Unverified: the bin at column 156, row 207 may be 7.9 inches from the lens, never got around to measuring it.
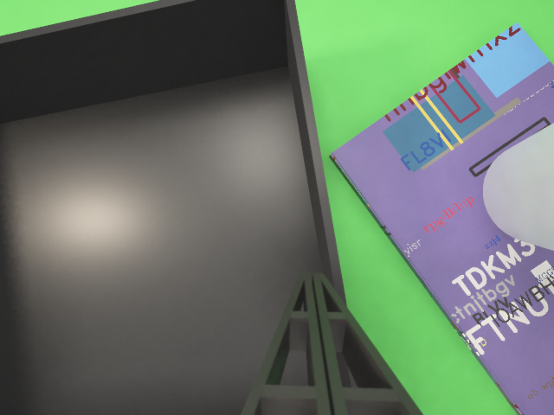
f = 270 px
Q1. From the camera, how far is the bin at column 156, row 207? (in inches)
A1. Approximately 7.5 inches.

